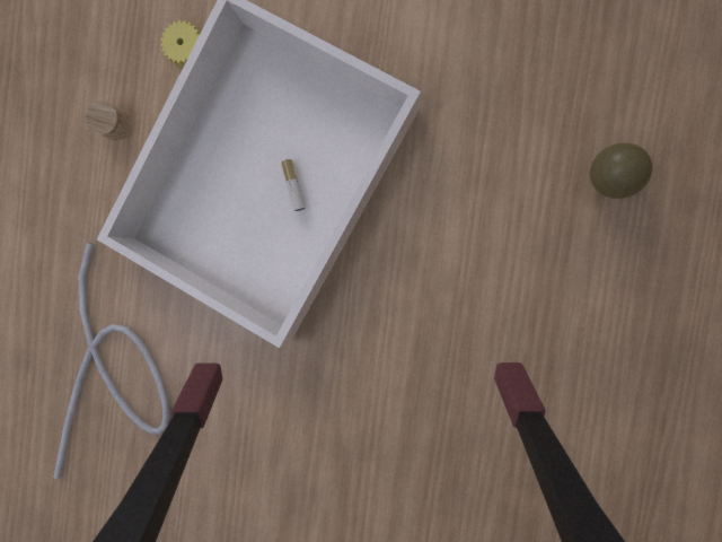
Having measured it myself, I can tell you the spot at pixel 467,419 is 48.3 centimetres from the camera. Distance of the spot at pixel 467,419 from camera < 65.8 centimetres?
yes
